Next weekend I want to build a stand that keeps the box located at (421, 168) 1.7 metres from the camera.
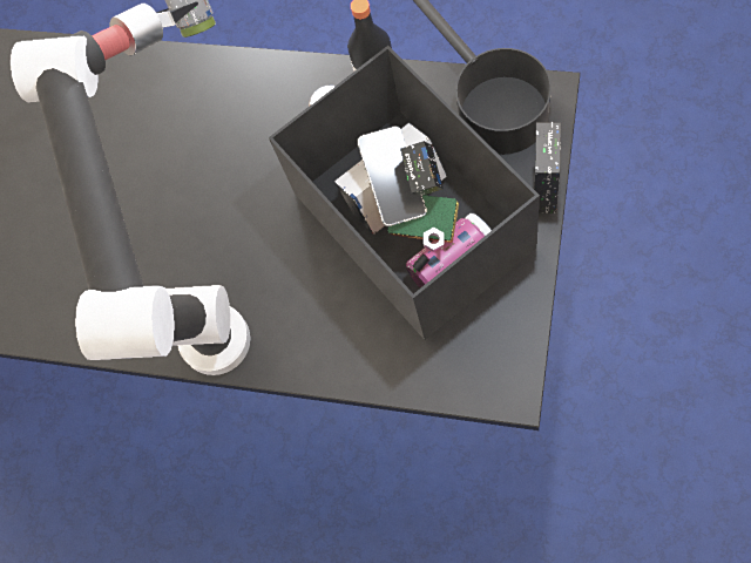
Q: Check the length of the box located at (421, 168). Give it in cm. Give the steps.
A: Depth ≈ 166.7 cm
Edge pixels: (414, 143), (427, 193)
Size in the image = √((427 - 414)² + (193 - 143)²) = 52 px
Focal length ≈ 1030 px
Actual size = depth × size in the image / focal length = 166.7 × 52 / 1030 = 8.4 cm
